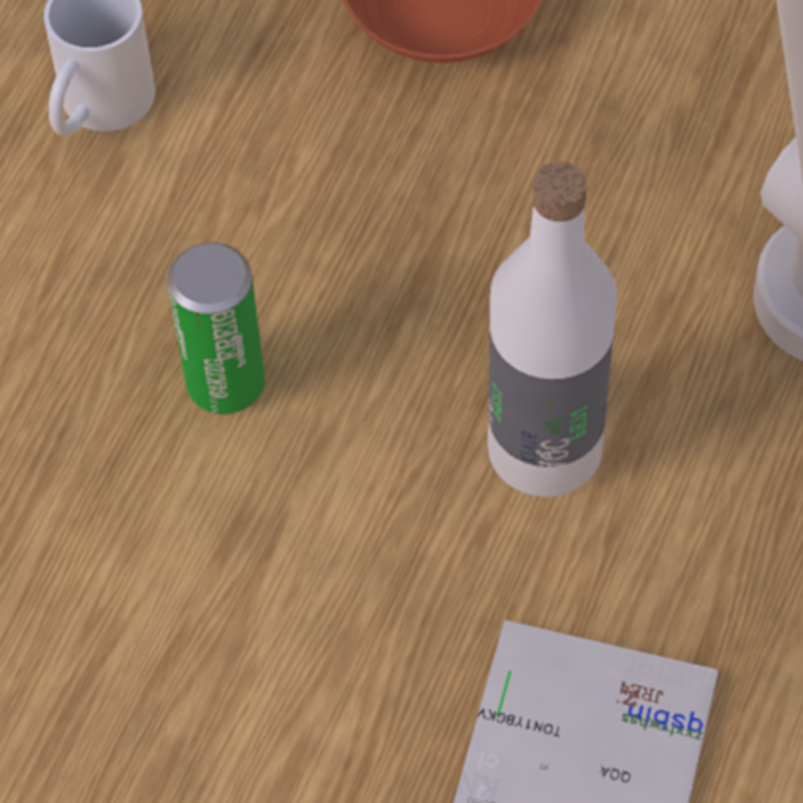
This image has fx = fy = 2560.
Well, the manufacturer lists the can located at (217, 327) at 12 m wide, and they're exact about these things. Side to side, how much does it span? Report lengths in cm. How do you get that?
12 m can't be right, so I'll go by the picture.
Depth ≈ 162.1 cm
Edges: (176, 334), (257, 323)
Size in the image = √((257 - 176)² + (334 - 323)²) = 82 px
True size = depth × size in the image / focal length = 162.1 × 82 / 2560 = 5.2 cm
